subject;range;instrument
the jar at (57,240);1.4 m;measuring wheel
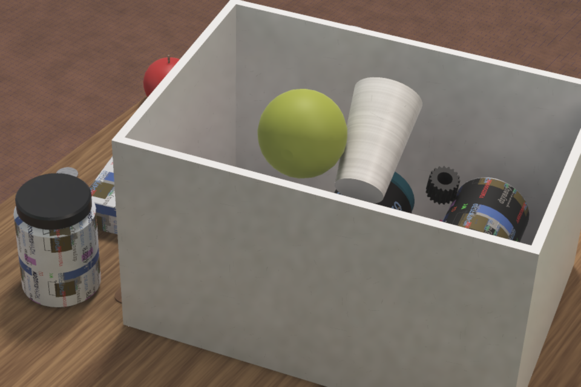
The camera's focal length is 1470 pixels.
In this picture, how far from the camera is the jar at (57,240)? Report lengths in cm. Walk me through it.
Distance ≈ 140.0 cm (as stated)
Answer: 140.0 cm
